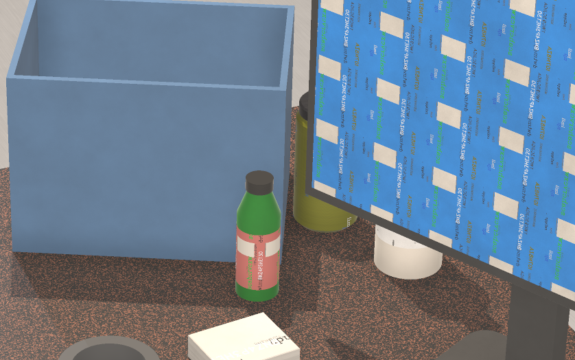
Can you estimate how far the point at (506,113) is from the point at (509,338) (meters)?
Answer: I'd say 0.26 m.
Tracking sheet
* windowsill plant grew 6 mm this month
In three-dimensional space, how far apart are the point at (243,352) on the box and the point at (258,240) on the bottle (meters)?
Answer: roughly 0.15 m
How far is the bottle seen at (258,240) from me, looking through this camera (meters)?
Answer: Estimated at 2.67 m.
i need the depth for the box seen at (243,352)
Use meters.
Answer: About 2.58 m.
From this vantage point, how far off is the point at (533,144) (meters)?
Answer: Roughly 2.41 m from the viewpoint.
